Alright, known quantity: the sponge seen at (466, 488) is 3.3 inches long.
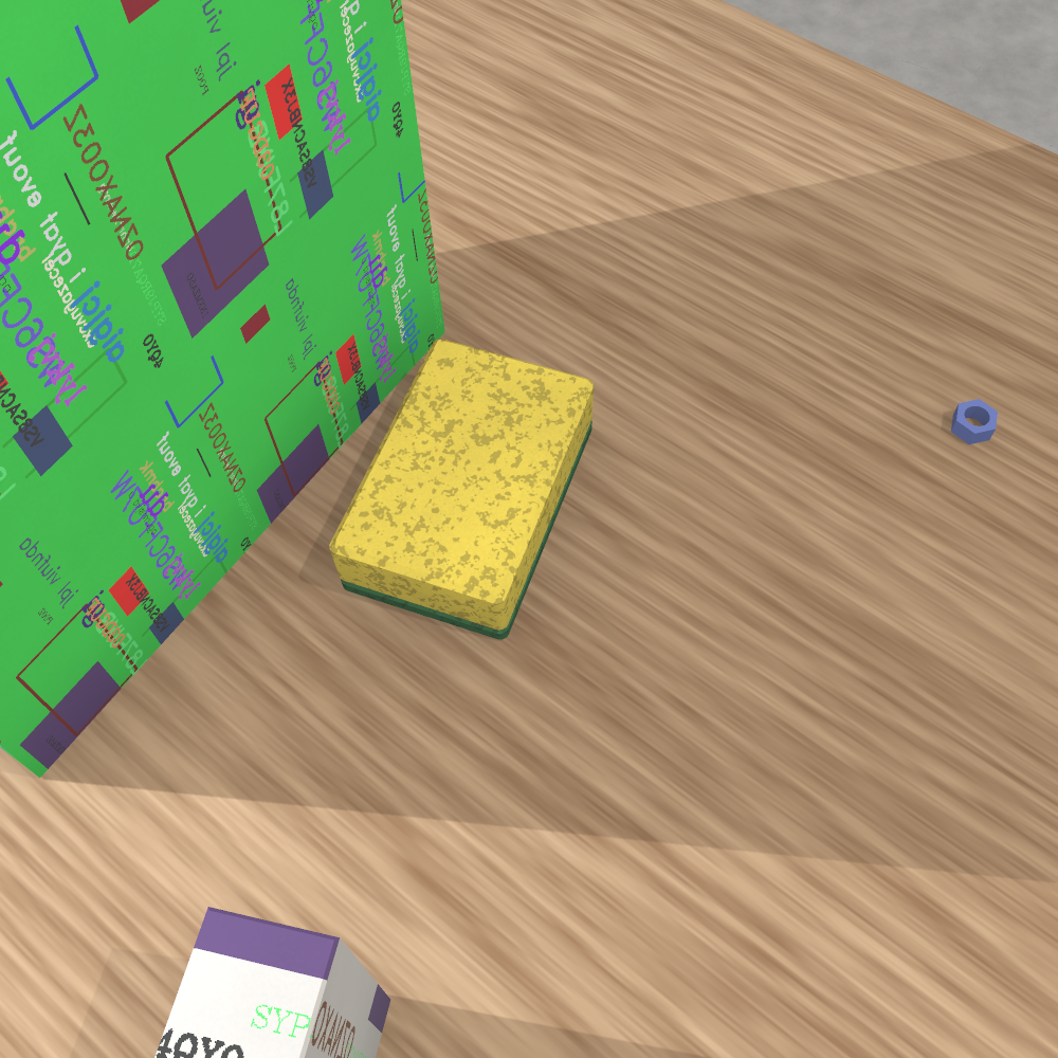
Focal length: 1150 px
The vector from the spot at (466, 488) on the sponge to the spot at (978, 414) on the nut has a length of 6.6 inches.
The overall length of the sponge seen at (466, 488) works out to 3.3 inches.
